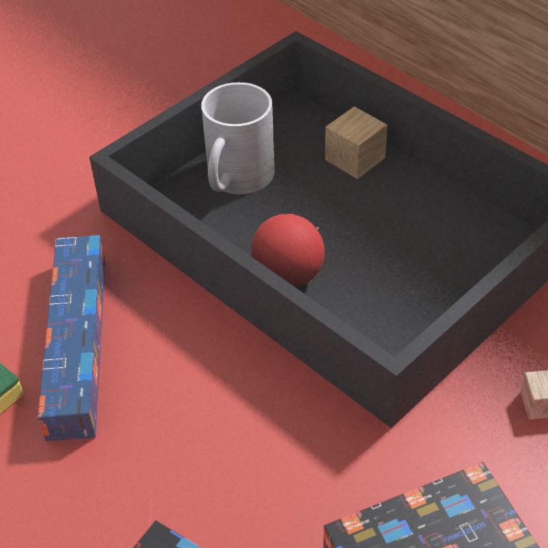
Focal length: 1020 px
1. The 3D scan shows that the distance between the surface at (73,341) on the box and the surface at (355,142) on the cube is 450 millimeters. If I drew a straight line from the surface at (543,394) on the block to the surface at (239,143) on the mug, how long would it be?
The segment joining the surface at (543,394) on the block and the surface at (239,143) on the mug has a length of 484 millimeters.
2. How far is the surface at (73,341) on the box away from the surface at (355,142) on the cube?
The vector from the surface at (73,341) on the box to the surface at (355,142) on the cube has a length of 450 millimeters.
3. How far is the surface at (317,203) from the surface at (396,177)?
Measured point to point, the surface at (317,203) and the surface at (396,177) are 117 millimeters apart.
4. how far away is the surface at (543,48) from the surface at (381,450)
The segment joining the surface at (381,450) and the surface at (543,48) has a length of 796 millimeters.
